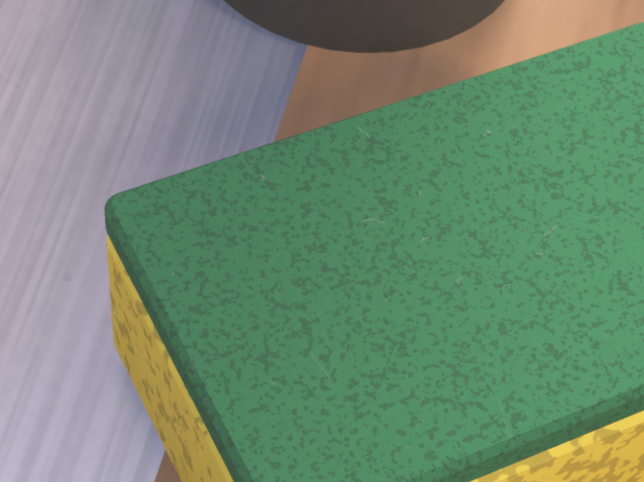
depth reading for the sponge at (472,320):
10 inches
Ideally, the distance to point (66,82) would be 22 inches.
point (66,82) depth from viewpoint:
12.7 inches
